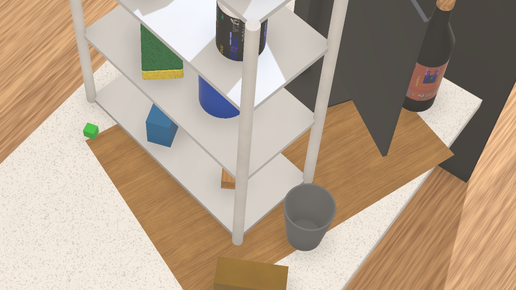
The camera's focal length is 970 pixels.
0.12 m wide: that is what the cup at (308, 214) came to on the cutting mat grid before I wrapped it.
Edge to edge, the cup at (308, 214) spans 0.12 m.
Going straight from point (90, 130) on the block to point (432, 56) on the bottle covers 0.85 m.
